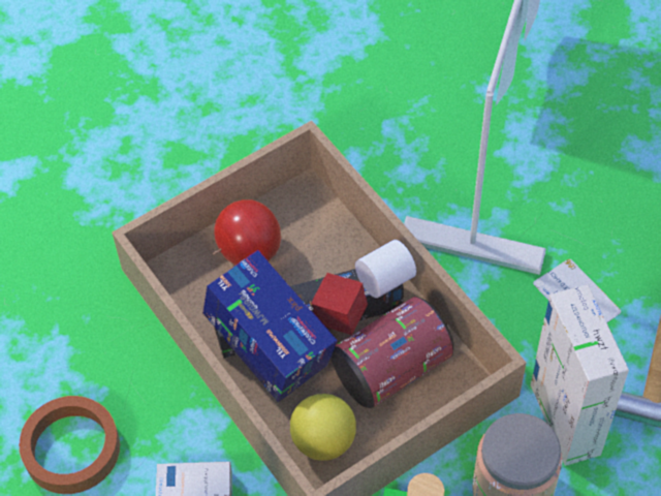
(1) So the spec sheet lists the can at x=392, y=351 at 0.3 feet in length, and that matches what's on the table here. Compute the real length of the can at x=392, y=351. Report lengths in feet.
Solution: 0.3 feet.
